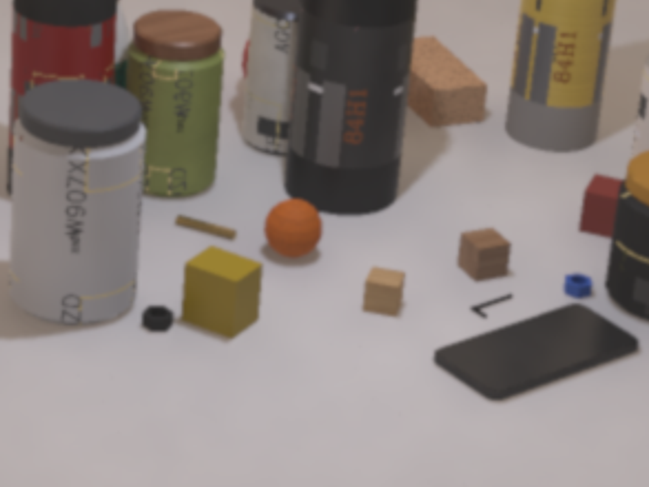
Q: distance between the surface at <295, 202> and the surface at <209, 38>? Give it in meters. 0.14
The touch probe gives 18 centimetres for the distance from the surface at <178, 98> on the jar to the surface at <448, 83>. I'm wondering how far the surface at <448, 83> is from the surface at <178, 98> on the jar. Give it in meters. 0.18
